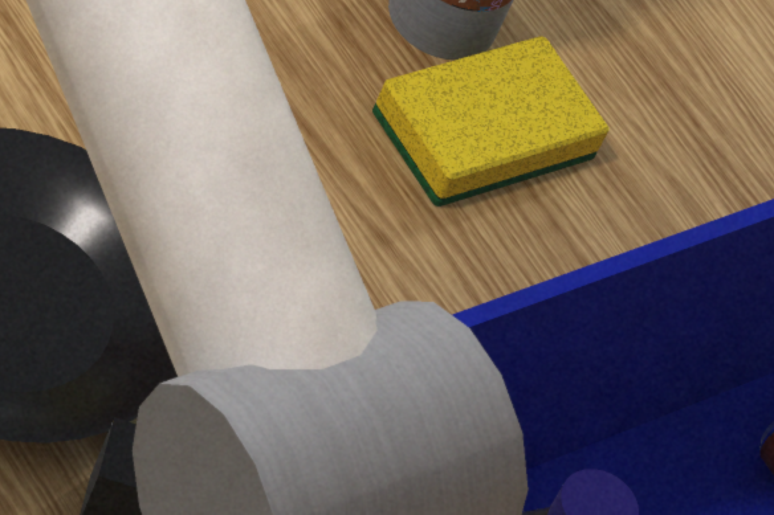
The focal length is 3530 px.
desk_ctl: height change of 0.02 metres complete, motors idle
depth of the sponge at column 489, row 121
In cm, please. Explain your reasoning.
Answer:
True size ≈ 7.1 cm
Edges: (471, 56), (510, 184)
Size in pixels = √((510 − 471)² + (184 − 56)²) = 134 px
Distance from the camera = focal length × true size ÷ size in pixels = 3530 × 7.1 ÷ 134 = 187.0 cm
